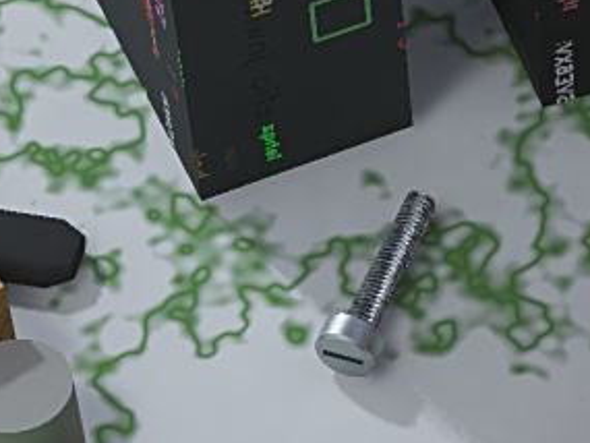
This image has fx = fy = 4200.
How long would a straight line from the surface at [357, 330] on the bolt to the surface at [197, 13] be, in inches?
3
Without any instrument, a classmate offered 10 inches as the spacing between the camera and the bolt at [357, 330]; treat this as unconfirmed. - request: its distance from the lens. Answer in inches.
39
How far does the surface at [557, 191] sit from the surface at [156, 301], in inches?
4
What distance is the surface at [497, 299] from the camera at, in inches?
40
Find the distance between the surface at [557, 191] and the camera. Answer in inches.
40
